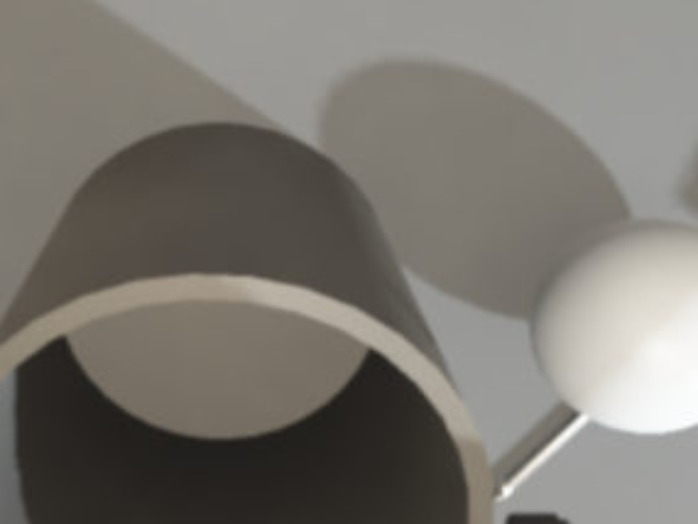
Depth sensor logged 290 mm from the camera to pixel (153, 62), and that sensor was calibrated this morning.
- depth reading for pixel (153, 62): 290 mm
